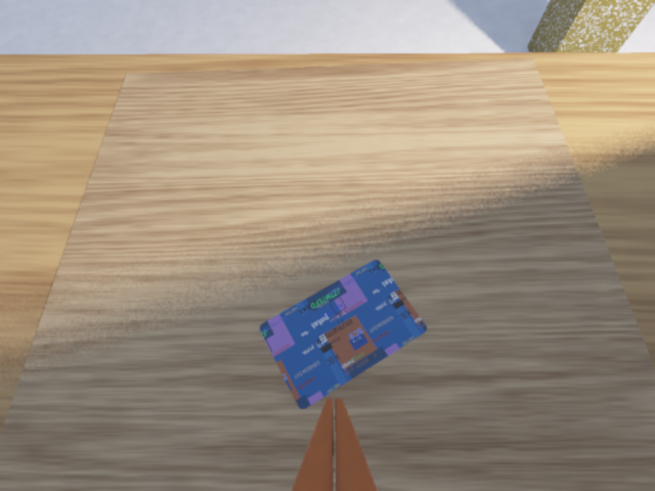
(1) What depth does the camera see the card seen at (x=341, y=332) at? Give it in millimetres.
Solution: 208 millimeters
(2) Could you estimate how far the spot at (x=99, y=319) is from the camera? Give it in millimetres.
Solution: 218 millimeters
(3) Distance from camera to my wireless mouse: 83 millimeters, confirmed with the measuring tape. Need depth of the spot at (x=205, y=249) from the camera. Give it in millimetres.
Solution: 237 millimeters
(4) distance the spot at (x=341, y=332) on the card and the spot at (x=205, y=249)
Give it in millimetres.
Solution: 107 millimeters
